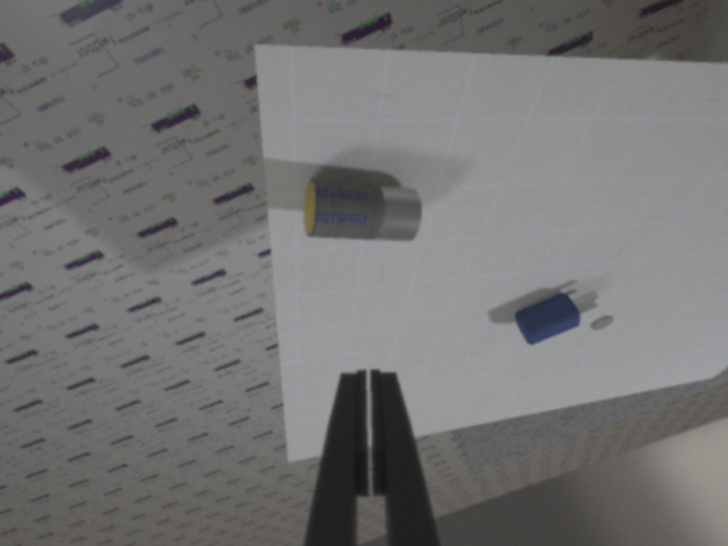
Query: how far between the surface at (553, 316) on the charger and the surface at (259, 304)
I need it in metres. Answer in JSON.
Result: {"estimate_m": 1.019}
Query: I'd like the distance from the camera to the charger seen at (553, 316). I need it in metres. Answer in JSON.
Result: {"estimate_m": 0.296}
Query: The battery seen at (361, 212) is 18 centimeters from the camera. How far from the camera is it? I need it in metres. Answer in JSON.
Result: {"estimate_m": 0.18}
